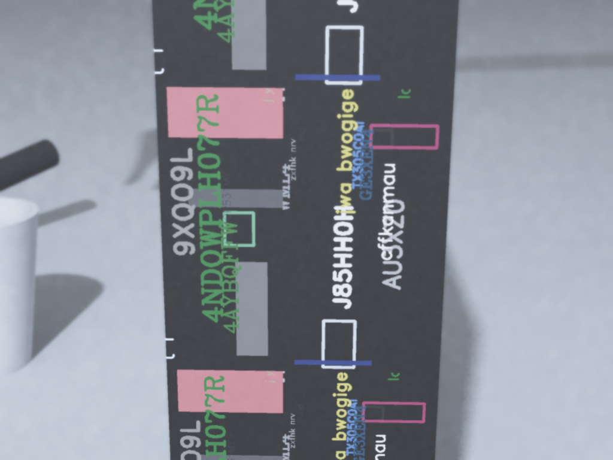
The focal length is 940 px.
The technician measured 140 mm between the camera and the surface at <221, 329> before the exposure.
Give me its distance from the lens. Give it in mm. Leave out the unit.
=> 140
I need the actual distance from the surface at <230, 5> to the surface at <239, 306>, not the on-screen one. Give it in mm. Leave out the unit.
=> 43
